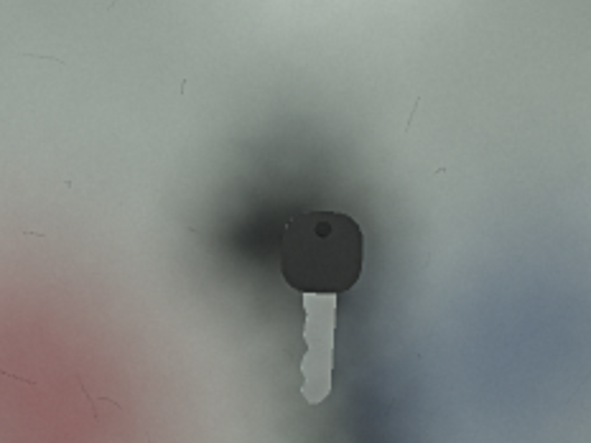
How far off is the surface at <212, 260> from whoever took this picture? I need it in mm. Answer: 180
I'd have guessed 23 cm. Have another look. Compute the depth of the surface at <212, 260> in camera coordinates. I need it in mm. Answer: 180
